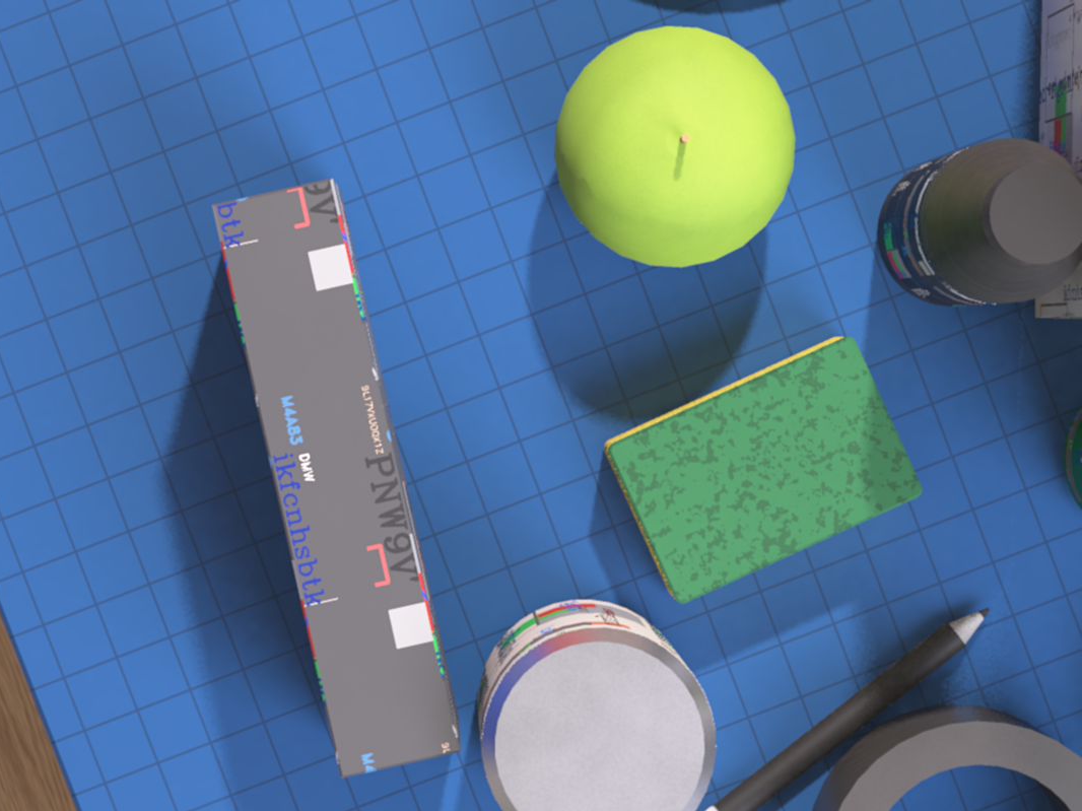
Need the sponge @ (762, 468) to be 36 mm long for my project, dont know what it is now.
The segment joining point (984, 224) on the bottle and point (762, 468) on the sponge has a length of 148 mm.
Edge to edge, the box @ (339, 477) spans 41 mm.
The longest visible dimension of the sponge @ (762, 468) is 93 mm.
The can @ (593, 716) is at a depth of 938 mm.
